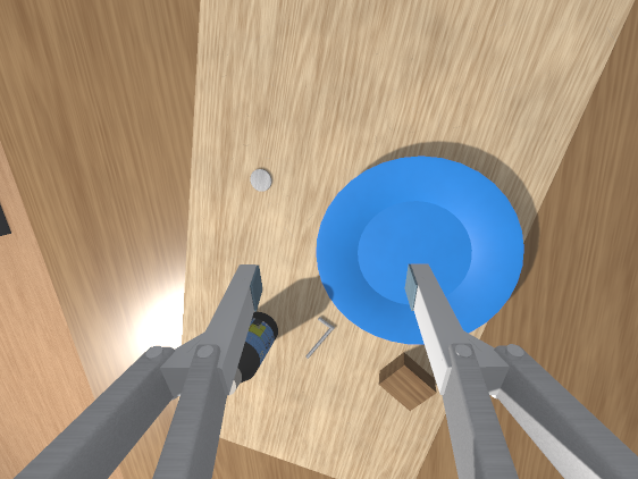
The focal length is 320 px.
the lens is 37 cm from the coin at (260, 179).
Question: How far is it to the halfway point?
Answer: 18.5 cm

